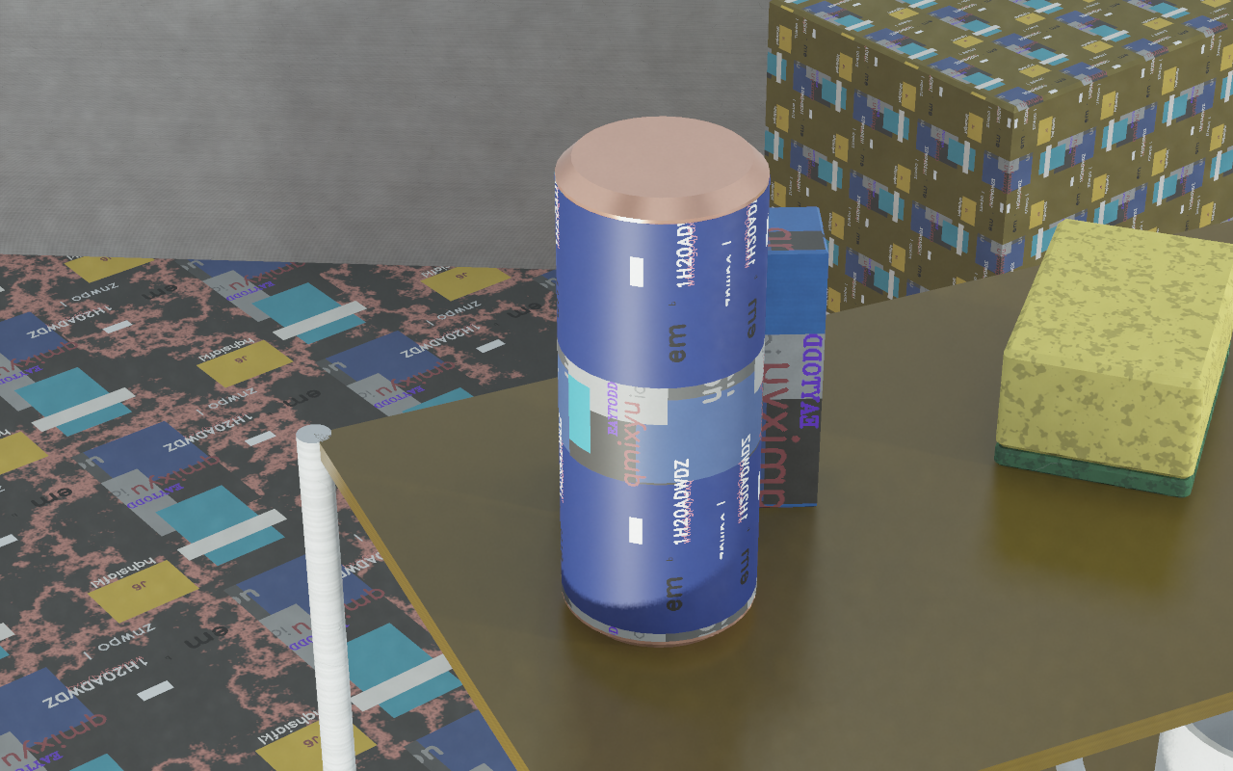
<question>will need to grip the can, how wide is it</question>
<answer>5.2 cm</answer>
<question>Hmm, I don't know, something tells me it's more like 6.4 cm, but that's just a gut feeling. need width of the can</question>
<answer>5.2 cm</answer>
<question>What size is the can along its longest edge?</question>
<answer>13.9 cm</answer>
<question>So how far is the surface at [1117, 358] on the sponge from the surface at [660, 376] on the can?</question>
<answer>16.5 cm</answer>
